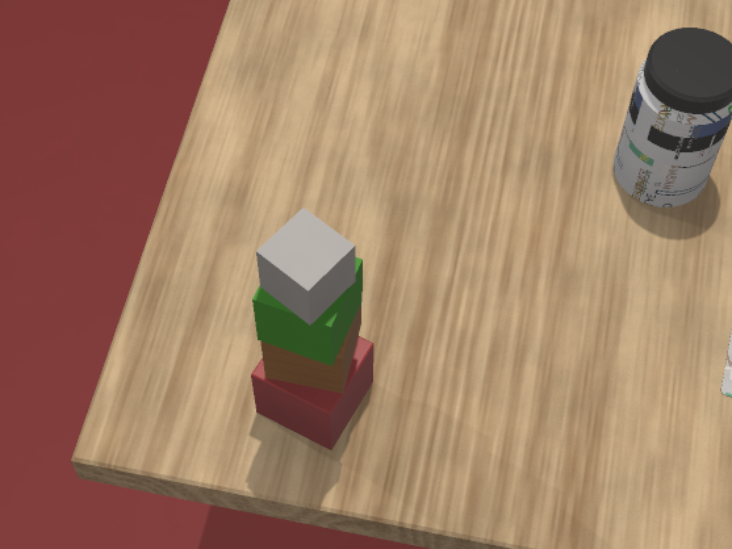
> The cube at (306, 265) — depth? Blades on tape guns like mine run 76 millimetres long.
622 millimetres or so.
